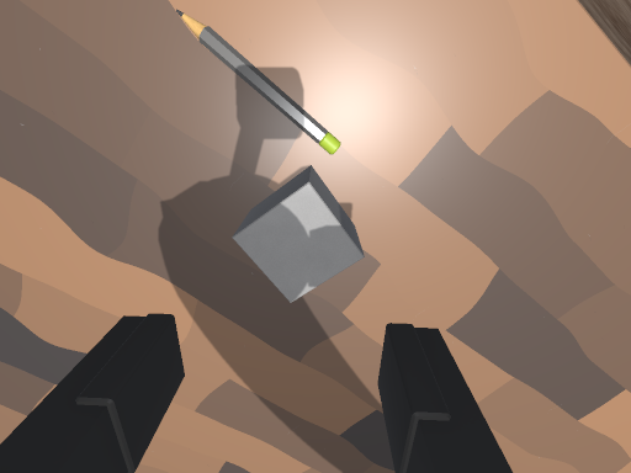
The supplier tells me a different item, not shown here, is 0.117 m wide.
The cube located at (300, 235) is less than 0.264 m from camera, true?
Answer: Yes.
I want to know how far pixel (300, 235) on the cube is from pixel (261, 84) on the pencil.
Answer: I'd say 0.091 m.
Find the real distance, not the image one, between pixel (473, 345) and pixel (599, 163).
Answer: roughly 0.161 m
